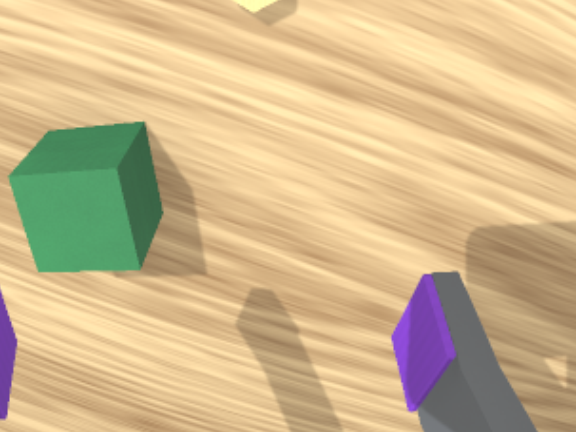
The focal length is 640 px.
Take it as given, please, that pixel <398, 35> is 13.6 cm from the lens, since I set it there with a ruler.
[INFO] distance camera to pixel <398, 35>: 13.6 cm
